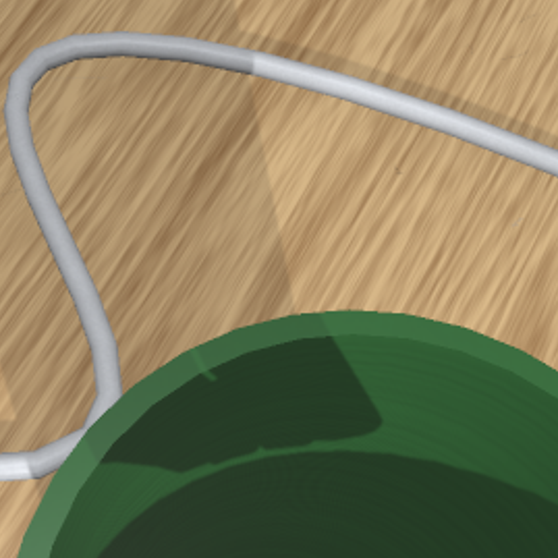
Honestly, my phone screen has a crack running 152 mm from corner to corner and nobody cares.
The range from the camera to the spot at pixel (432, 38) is 281 mm.
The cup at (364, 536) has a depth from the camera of 156 mm.
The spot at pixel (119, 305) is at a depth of 229 mm.
